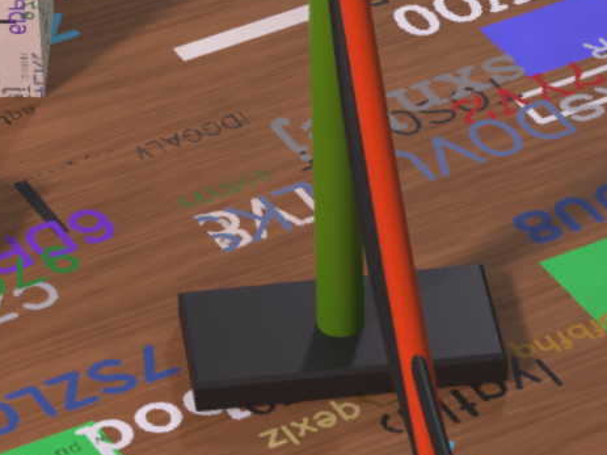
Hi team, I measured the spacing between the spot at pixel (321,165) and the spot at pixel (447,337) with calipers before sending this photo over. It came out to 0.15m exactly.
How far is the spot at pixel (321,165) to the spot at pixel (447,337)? 0.15m.
